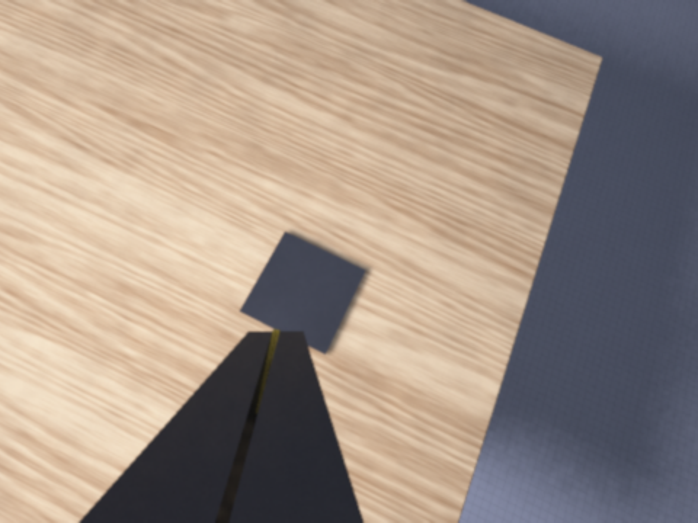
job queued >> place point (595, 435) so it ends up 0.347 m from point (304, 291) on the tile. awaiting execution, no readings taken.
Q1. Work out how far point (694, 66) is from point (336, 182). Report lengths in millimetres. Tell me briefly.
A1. Roughly 2157 millimetres.

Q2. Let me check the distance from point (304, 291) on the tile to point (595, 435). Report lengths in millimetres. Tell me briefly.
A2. It comes to 1274 millimetres.

